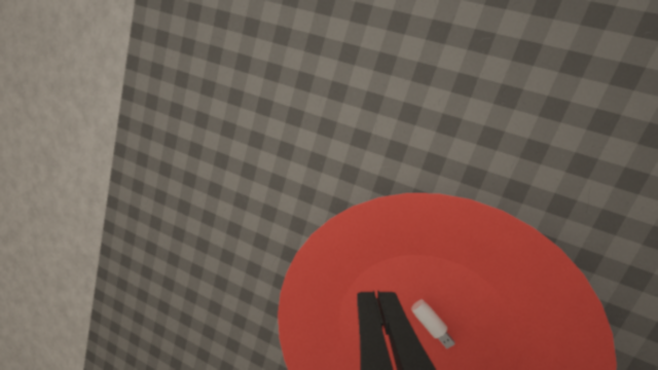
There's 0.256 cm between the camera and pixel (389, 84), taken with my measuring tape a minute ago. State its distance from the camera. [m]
0.256 cm can't be right. It looks like about 0.256 meters.
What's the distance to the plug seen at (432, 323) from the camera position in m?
0.257 meters
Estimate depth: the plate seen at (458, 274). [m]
0.258 meters
